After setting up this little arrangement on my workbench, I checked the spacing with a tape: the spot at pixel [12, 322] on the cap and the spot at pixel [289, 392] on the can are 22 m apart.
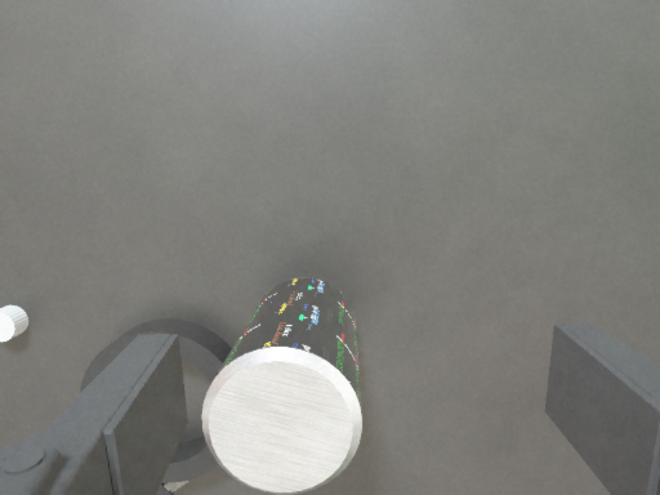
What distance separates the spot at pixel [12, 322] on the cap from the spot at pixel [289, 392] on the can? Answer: I think there's been a mix-up: it looks like 22 cm, not 22 m.
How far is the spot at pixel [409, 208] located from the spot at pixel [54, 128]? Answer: Approx. 22.5 cm.
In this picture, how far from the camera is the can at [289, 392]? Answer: Approx. 18.5 cm.
